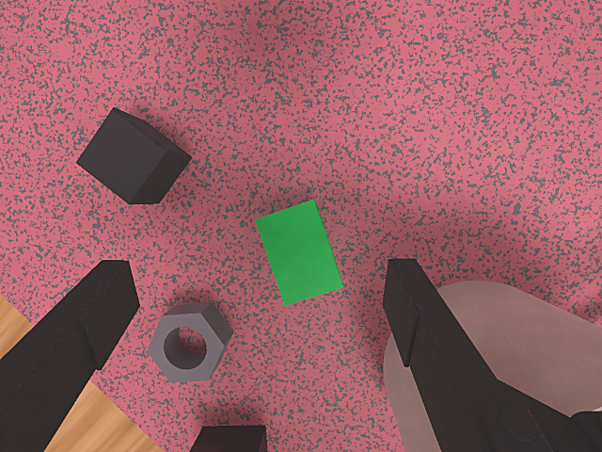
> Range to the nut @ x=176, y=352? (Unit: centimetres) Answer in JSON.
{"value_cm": 17}
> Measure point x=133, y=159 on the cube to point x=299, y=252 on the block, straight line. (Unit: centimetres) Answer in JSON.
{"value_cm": 8}
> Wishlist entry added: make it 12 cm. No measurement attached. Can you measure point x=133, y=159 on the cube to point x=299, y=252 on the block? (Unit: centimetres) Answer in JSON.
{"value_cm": 8}
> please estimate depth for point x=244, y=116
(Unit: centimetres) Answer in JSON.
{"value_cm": 17}
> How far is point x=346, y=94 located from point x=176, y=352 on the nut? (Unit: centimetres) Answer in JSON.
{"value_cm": 15}
